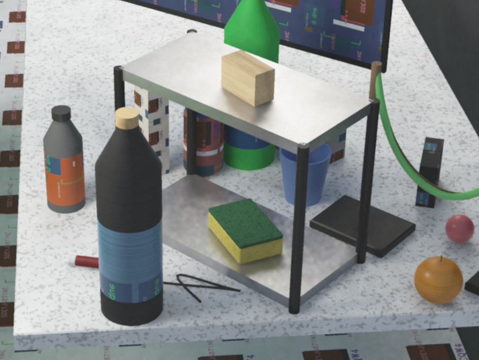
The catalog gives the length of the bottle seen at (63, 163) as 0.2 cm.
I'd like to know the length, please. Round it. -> 0.2 cm can't be right. It looks like about 0.2 m.
